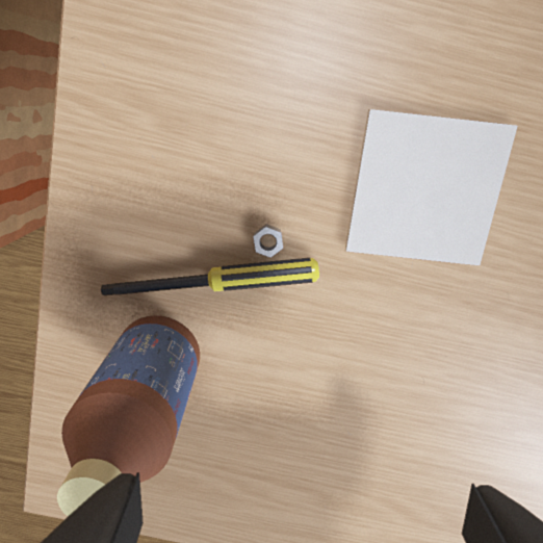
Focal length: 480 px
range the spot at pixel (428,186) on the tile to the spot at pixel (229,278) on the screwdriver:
148 millimeters
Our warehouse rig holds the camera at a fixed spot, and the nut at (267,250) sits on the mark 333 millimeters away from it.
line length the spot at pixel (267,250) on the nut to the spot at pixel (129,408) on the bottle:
138 millimeters
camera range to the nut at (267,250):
333 millimeters
